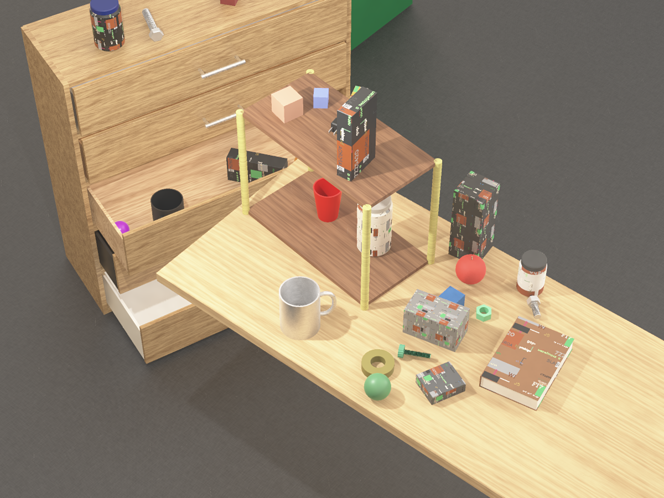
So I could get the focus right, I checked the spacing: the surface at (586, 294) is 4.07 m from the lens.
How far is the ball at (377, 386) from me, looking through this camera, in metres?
2.86 m
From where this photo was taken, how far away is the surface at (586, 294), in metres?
4.07 m
